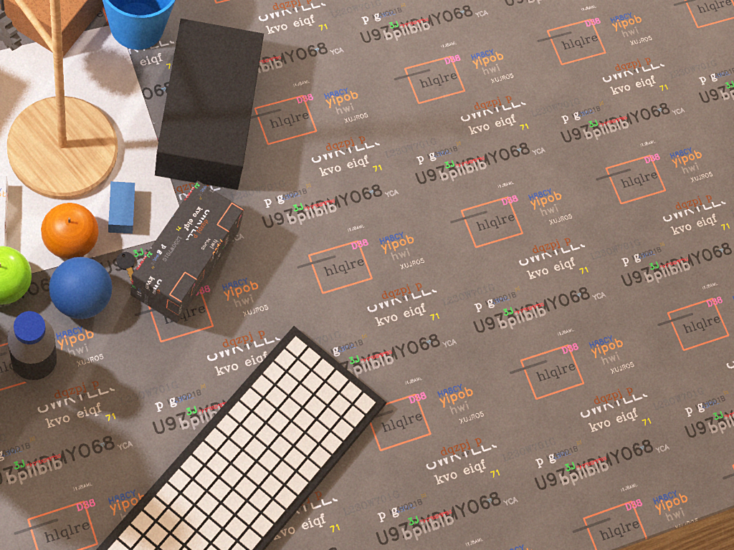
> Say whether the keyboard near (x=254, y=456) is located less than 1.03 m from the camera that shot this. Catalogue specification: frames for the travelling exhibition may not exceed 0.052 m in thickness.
No.
